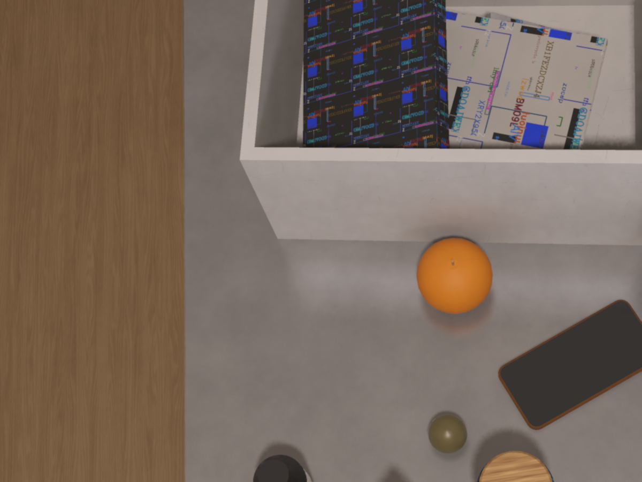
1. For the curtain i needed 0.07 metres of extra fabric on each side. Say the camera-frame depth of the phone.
1.39 metres
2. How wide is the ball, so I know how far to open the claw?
0.04 metres
